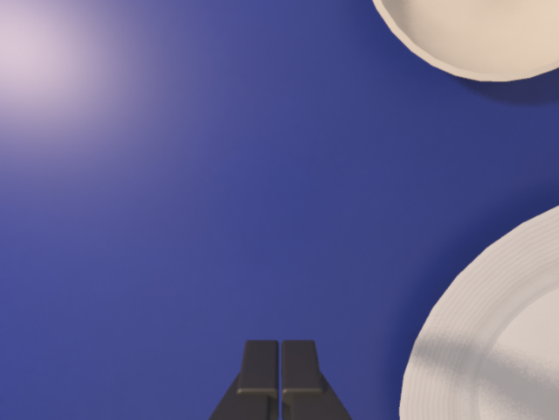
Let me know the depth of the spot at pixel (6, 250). Roughly 0.206 metres.
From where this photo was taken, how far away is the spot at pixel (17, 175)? It's roughly 0.198 metres from the lens.
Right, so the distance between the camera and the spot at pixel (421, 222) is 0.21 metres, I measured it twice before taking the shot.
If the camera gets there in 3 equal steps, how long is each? It works out to 0.07 metres.
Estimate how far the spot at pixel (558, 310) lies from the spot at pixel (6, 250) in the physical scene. Straight line: 0.309 metres.
